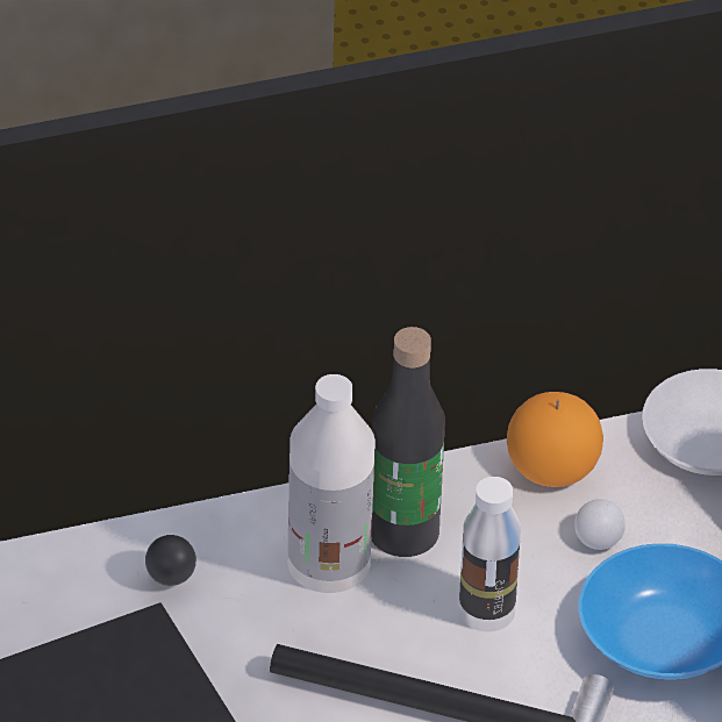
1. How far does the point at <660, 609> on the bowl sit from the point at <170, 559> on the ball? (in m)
0.41m
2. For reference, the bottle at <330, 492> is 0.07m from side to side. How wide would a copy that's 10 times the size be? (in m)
0.7m
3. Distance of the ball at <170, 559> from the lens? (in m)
4.69m
